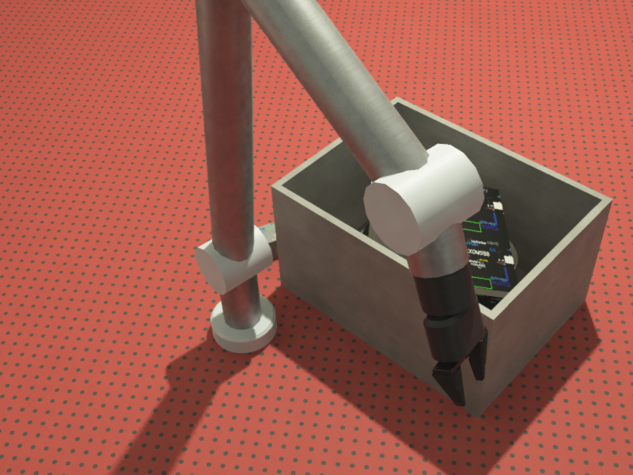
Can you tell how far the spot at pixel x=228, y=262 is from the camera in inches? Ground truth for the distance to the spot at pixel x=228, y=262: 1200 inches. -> About 47.6 inches, going by the photo. Is 1200 inches a typo?
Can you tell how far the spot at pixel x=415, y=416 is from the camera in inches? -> 48.9 inches
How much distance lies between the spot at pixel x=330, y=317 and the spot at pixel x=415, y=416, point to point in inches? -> 8.8 inches
